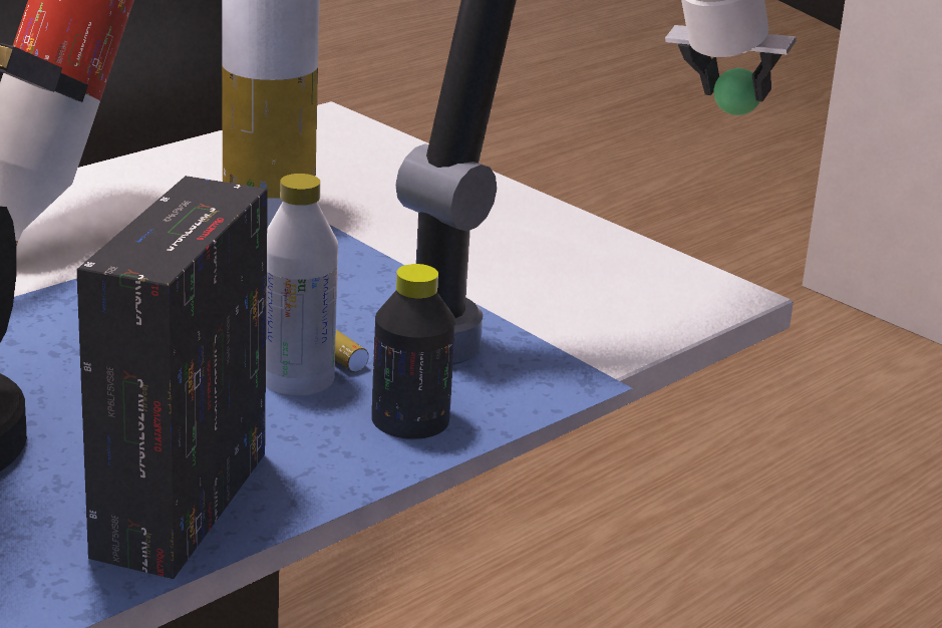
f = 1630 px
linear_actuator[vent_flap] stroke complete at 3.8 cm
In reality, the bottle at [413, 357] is 6 cm wide.
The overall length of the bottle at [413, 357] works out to 13 cm.
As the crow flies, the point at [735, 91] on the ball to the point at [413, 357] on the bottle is 53 cm.
